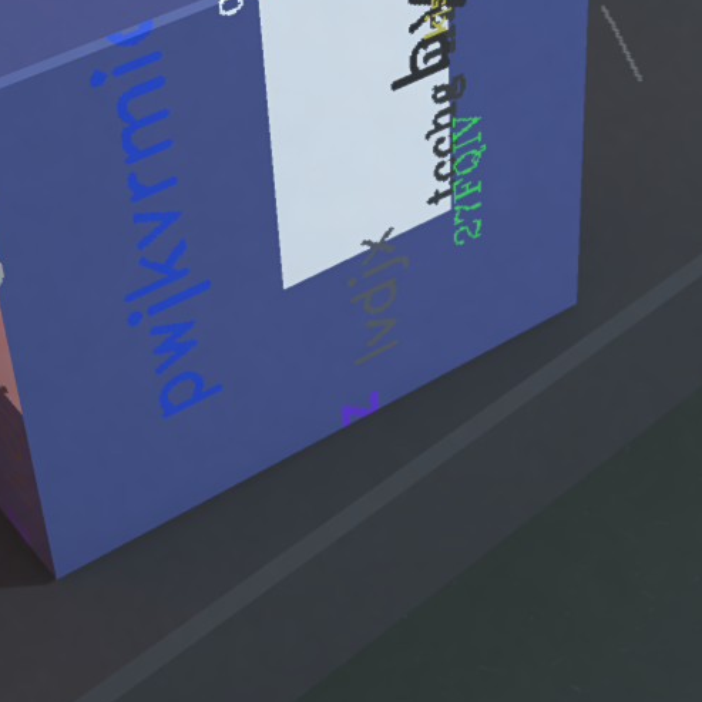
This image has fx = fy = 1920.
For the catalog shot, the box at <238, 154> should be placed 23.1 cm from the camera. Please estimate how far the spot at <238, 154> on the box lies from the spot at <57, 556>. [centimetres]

6 cm

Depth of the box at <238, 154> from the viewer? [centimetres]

23.6 cm

